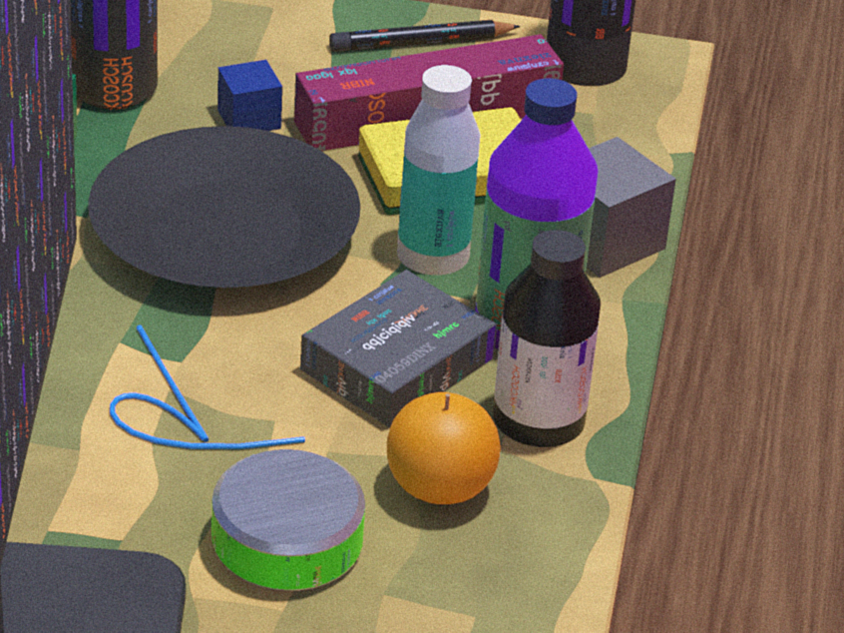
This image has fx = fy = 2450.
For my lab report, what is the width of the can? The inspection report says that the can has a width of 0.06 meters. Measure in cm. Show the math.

Real span = 6.0 cm (given)
No estimate is needed, so the answer is 6.0 cm.
